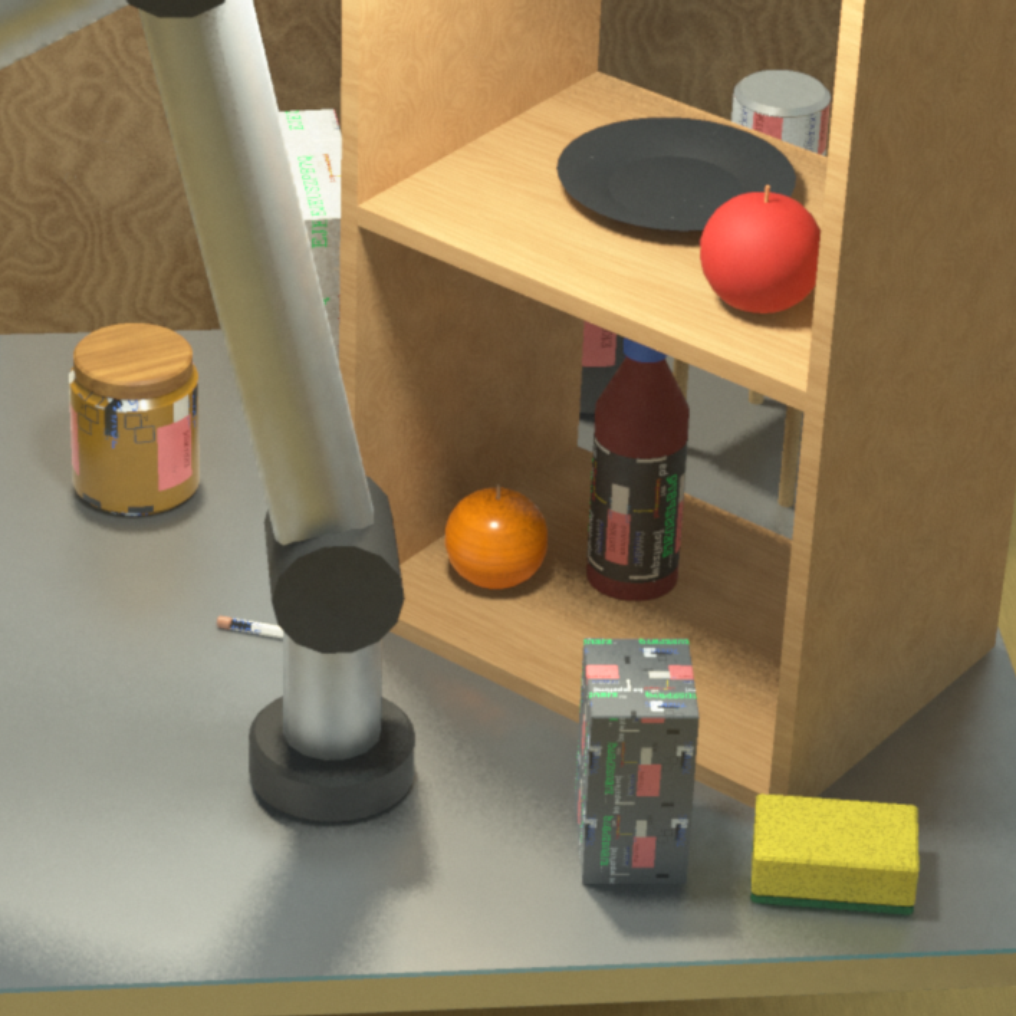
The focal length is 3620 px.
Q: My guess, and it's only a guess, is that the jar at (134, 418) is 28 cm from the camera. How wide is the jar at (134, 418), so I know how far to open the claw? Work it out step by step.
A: Depth: about 248.7 cm
Opposite edges: (71, 421), (198, 417)
Size in pixels = sqrt((198 - 71)^2 + (421 - 417)^2) = 127 px
Physical size = depth * size in pixels / focal length = 248.7 * 127 / 3620 = 8.7 cm
